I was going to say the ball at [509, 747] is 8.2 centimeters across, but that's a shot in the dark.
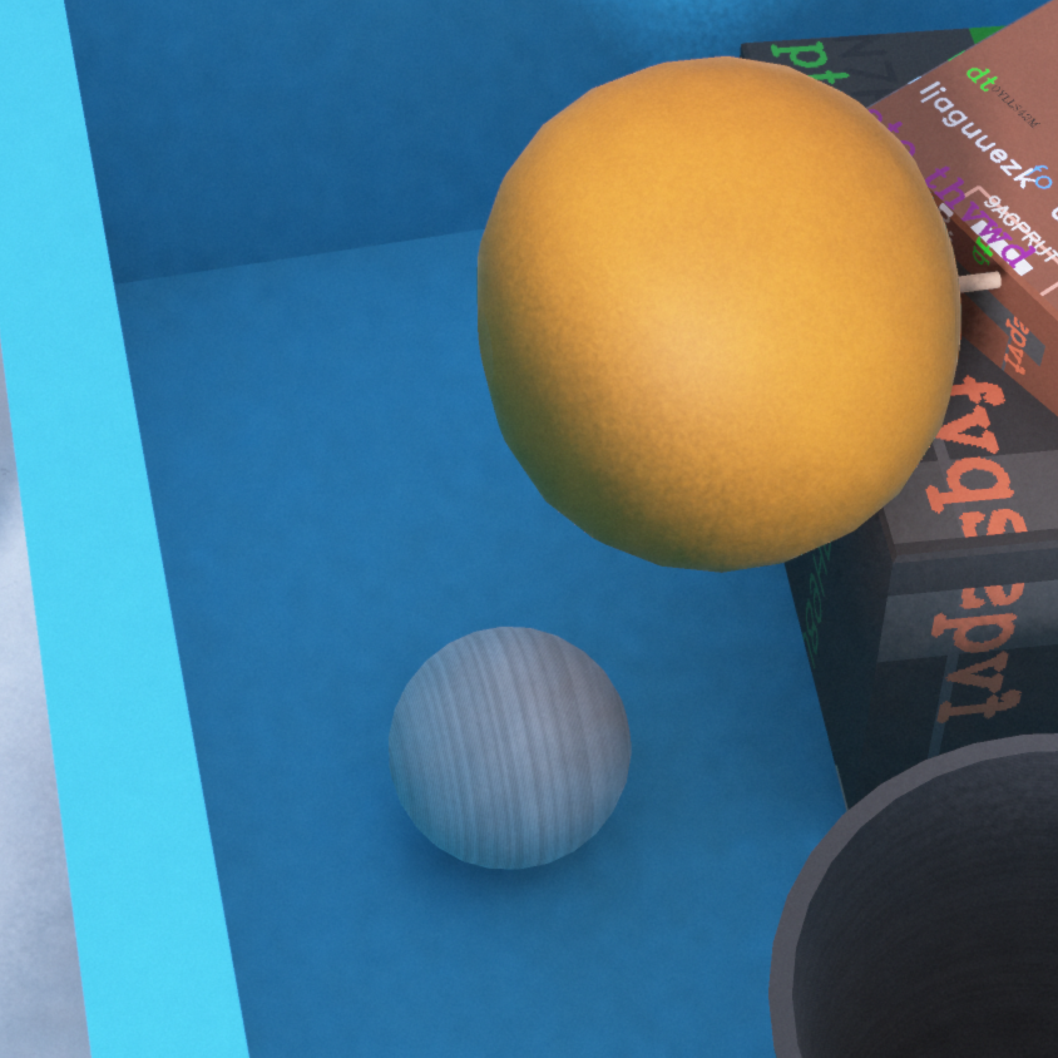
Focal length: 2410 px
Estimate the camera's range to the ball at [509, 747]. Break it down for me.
Real size ≈ 3.9 cm
Opposite edges: (424, 834), (595, 663)
Apparent size = √((595 − 424)² + (834 − 663)²) = 242 px
Distance from the camera = focal length × real size / apparent size = 2410 × 3.9 / 242 = 38.8 cm
